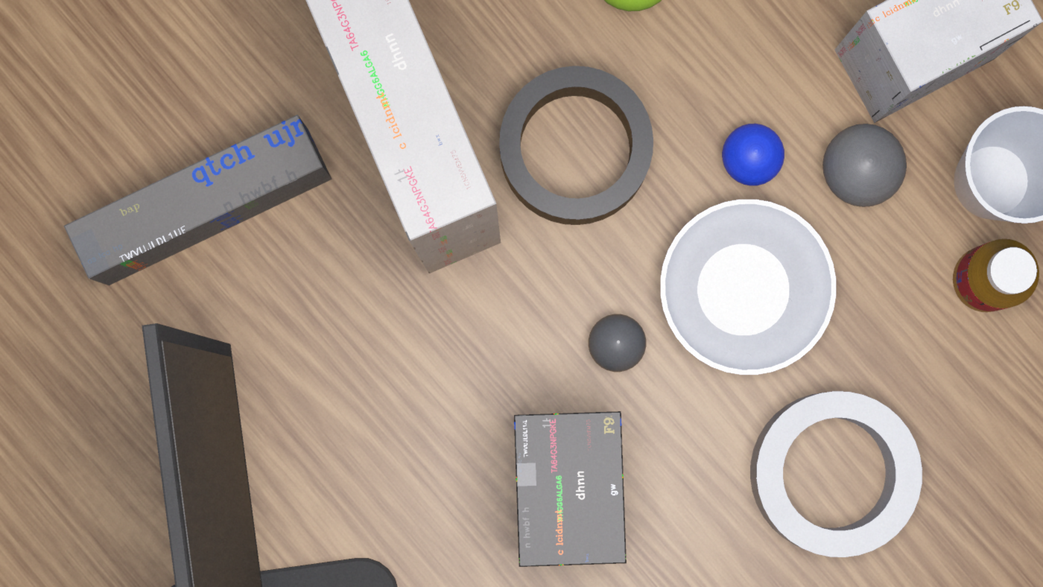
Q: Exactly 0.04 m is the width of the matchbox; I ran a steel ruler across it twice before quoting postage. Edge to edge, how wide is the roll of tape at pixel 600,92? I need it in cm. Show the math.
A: Depth ~ 166.5 cm
Endpoints: (499, 145), (652, 145)
Size in pixels = 652 - 499 = 153 px
Focal length ~ 2470 px
Real size = depth * size in pixels / focal length = 166.5 * 153 / 2470 = 10.3 cm
